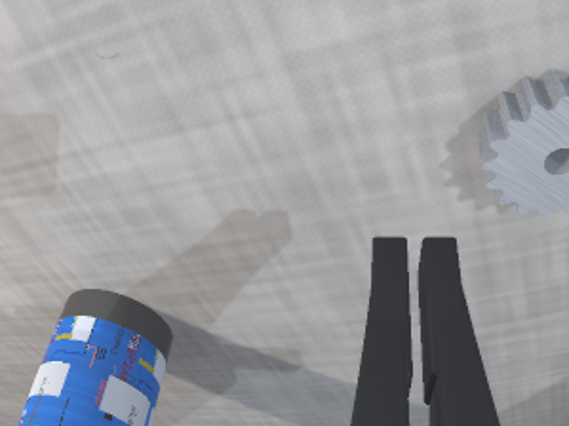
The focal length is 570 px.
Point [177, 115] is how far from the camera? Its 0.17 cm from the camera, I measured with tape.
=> It looks closer to 0.17 m, so I'd double-check that 0.17 cm.
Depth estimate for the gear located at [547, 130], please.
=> 0.139 m
